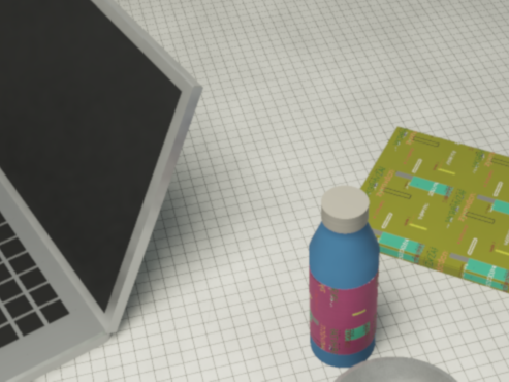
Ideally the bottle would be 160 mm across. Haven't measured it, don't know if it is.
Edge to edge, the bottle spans 45 mm.
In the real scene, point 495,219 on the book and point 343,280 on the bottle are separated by 200 mm, point to point.
